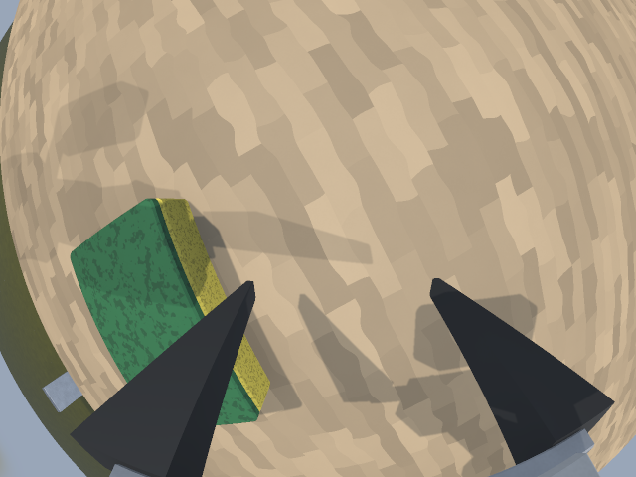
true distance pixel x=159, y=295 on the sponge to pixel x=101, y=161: 10.7 cm
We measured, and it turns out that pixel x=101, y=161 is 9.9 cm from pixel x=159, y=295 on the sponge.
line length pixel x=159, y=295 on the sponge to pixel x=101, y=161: 9.9 cm
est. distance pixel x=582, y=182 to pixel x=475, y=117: 8.7 cm
